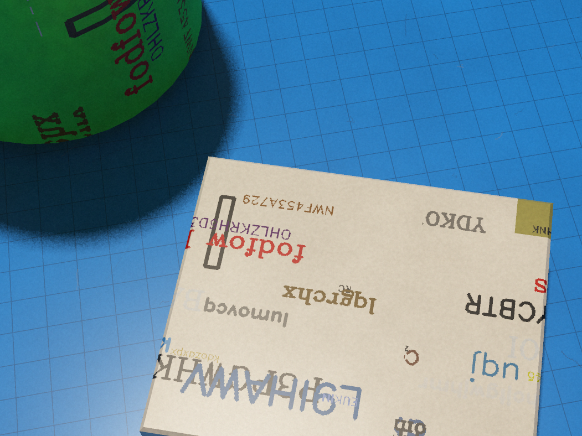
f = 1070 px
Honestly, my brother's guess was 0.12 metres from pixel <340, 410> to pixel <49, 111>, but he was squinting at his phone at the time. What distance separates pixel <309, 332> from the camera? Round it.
0.24 metres
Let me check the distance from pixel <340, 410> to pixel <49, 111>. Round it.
0.11 metres
